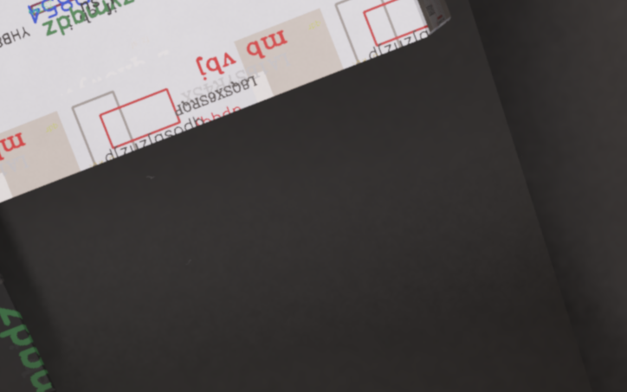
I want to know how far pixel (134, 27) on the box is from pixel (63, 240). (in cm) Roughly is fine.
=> approx. 14cm
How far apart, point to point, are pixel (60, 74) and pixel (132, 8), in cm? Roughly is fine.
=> approx. 3cm
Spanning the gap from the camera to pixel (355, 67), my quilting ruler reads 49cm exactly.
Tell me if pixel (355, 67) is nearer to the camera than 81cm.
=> yes
